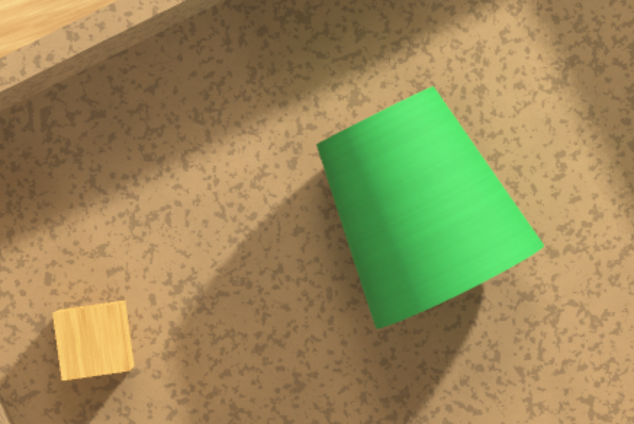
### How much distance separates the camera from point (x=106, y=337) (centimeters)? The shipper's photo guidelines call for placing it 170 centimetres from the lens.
Estimated at 91.2 centimetres.

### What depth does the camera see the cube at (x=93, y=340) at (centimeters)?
It's 91.2 centimetres away.

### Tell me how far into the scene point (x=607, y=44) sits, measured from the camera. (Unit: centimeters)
Roughly 94.1 centimetres.

